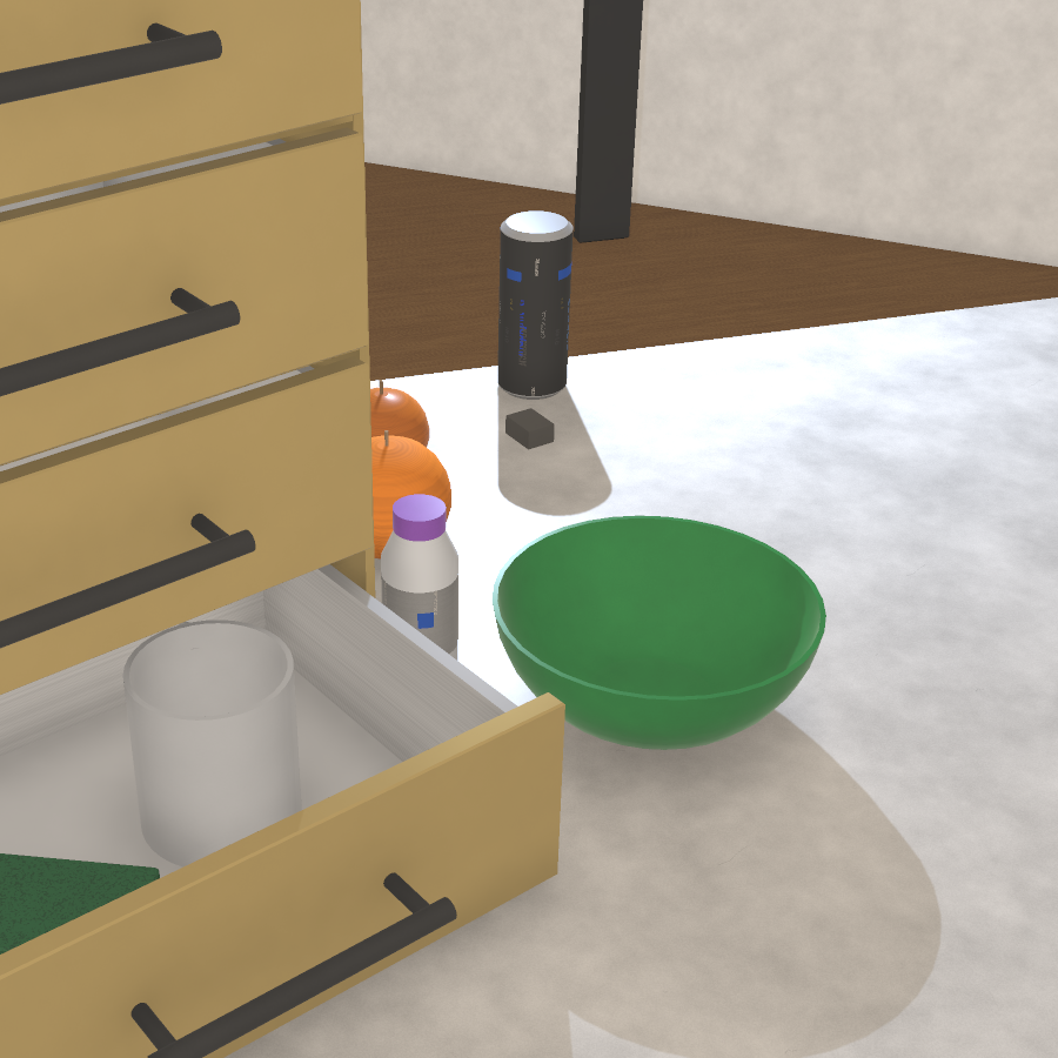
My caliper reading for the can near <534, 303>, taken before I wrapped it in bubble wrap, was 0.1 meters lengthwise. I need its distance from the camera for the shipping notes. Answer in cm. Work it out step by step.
Actual span ≈ 10.0 cm (your figure)
Opposite edges: (529, 399), (537, 211)
Apparent span = √((537 − 529)² + (399 − 211)²) = 188 px
Focal length ≈ 1710 px
Depth = focal length × actual span / apparent span = 1710 × 10.0 / 188 = 91.0 cm
